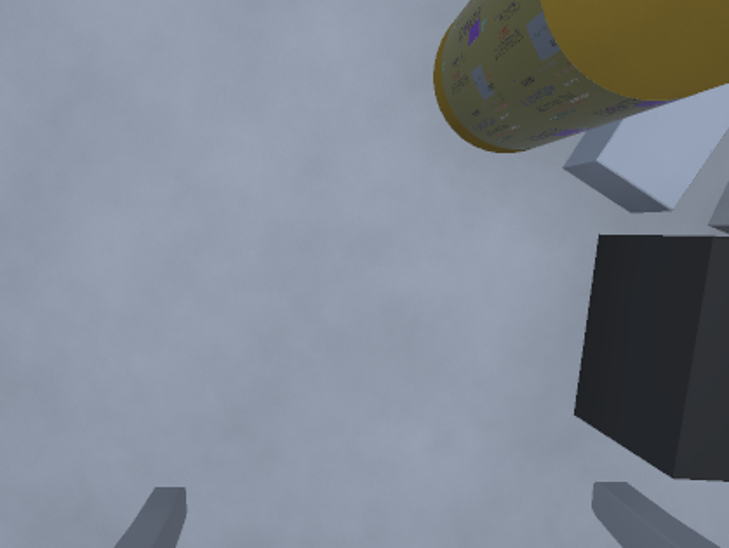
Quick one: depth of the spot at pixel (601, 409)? 28.1 cm.
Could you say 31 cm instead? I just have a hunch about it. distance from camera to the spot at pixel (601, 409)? 28.1 cm.
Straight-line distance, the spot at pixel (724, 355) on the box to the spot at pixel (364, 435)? 15.2 cm.
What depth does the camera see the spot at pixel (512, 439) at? 30.3 cm.
